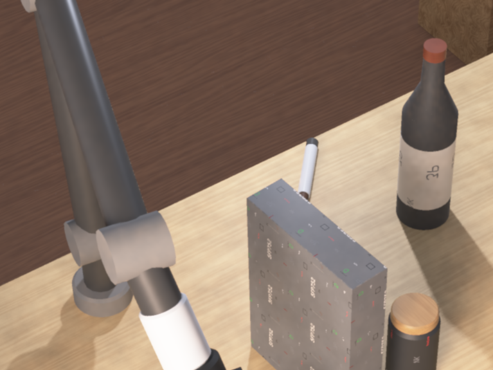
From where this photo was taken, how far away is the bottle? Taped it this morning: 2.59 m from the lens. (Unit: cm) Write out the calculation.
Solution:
Depth ≈ 259.0 cm (as stated)
Answer: 259.0 cm
